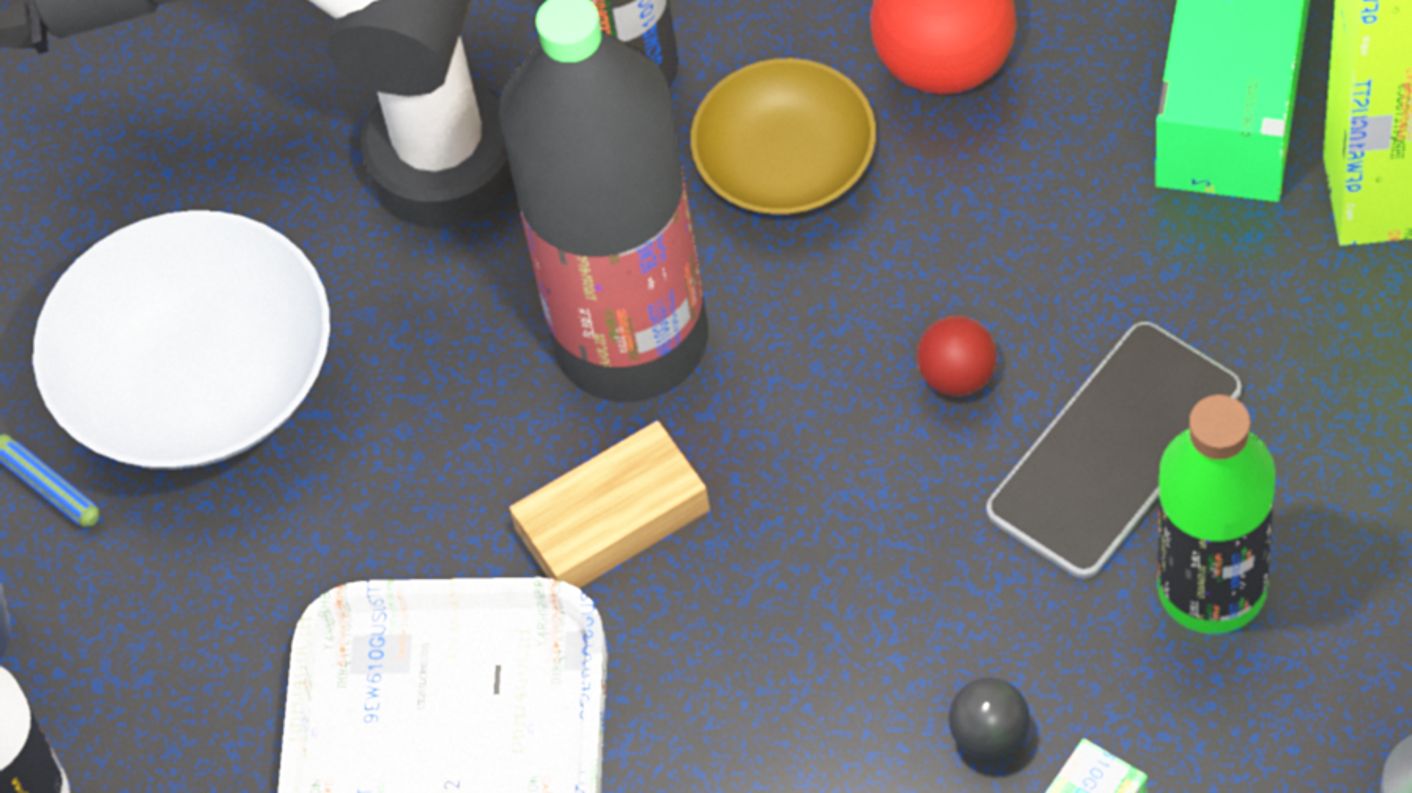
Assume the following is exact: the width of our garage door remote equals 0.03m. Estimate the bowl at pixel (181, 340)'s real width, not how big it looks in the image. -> 0.16m.
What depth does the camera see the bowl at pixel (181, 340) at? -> 2.28m.
